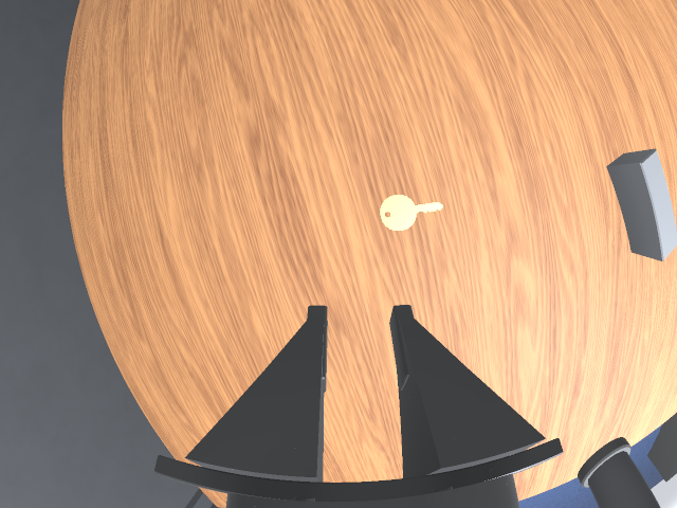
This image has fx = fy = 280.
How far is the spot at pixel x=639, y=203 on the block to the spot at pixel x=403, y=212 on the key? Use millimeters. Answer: 200mm
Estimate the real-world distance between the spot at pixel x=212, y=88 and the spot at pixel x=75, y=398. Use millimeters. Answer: 477mm
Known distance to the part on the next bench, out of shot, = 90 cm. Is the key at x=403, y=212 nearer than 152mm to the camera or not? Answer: no
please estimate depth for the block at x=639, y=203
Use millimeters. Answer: 122mm
